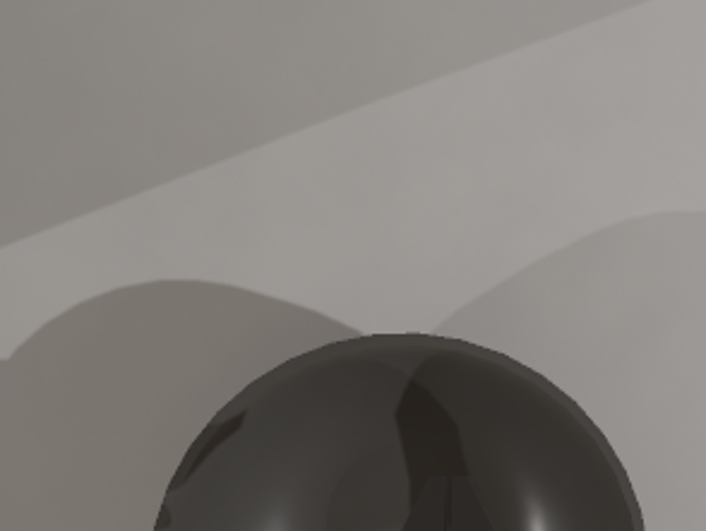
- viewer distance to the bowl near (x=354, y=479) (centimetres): 23.9
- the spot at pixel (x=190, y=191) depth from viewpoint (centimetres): 24.8
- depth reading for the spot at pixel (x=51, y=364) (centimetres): 25.3
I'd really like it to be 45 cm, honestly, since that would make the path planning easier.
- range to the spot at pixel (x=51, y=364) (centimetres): 25.3
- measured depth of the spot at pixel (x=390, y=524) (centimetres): 23.8
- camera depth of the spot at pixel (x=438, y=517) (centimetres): 14.6
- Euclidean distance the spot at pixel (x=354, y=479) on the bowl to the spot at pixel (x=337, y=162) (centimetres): 10.6
